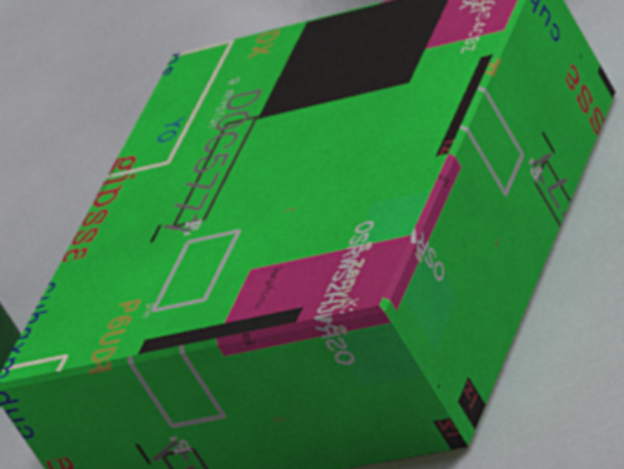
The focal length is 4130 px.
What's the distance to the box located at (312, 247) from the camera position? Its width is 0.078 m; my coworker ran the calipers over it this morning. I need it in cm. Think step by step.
True size ≈ 7.8 cm, as given
Opposite edges: (26, 324), (575, 186)
Size in the image = sqrt((575 - 26)^2 + (324 - 186)^2) = 566 px
Depth = focal length * true size / size in the image = 4130 * 7.8 / 566 = 56.9 cm
